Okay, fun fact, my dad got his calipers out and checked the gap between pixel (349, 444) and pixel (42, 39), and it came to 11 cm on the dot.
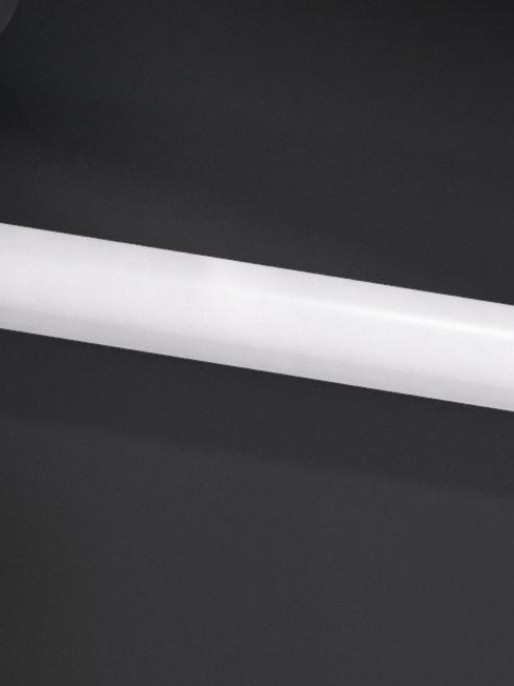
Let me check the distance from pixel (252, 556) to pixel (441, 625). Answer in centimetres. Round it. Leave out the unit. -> 4
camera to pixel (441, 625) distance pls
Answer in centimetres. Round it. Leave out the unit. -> 32
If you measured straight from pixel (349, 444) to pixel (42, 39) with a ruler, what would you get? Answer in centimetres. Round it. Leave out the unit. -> 11
